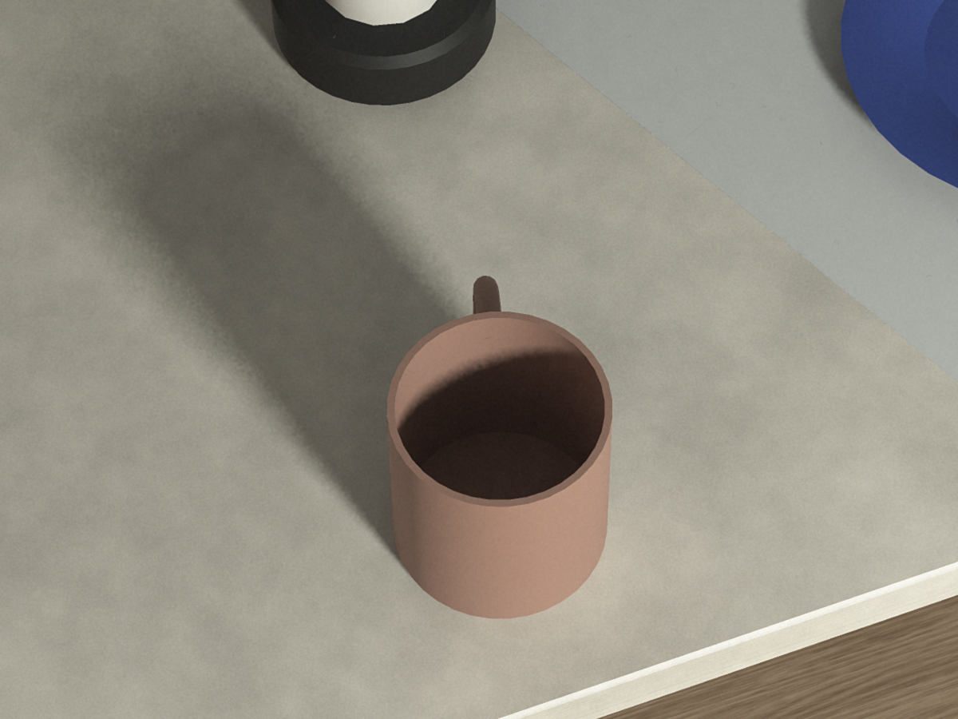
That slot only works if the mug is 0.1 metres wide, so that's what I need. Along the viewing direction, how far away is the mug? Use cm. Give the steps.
Physical size ≈ 8.6 cm
Opposite edges: (389, 446), (610, 446)
Size in pixels = 610 - 389 = 221 px
Focal length ≈ 3720 px
Depth = focal length × physical size / size in pixels = 3720 × 8.6 / 221 = 144.8 cm
